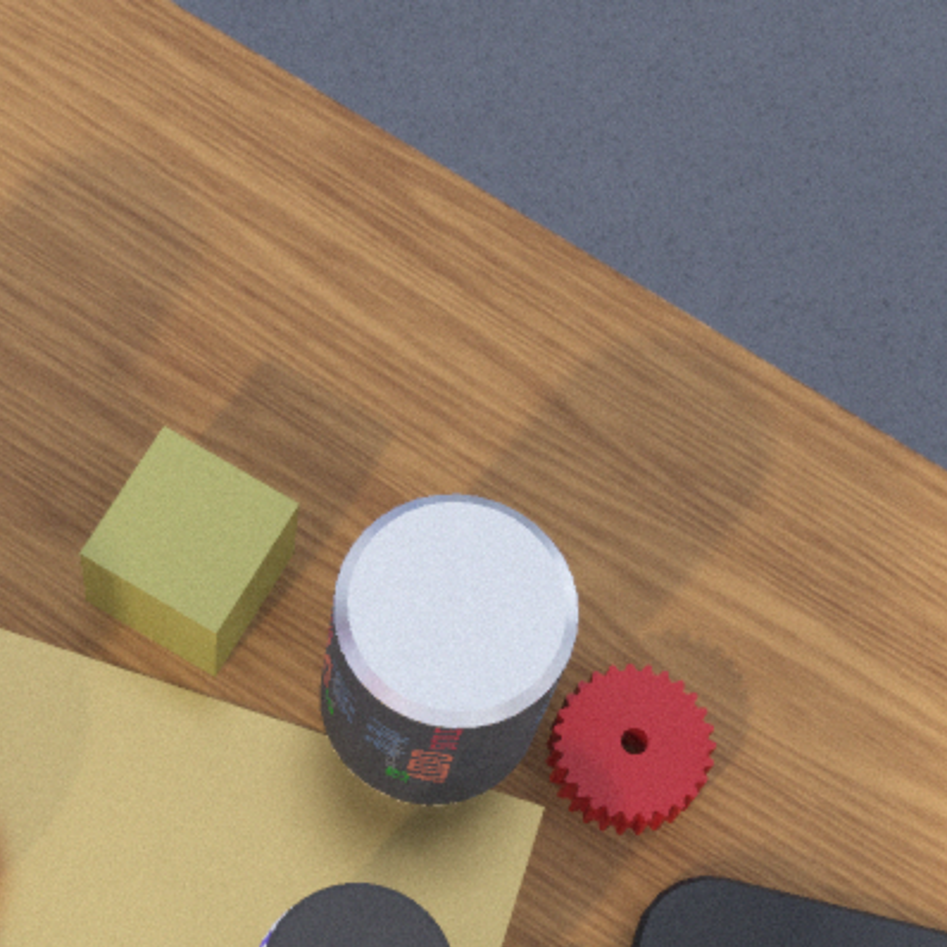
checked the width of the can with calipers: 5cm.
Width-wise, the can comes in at 5cm.
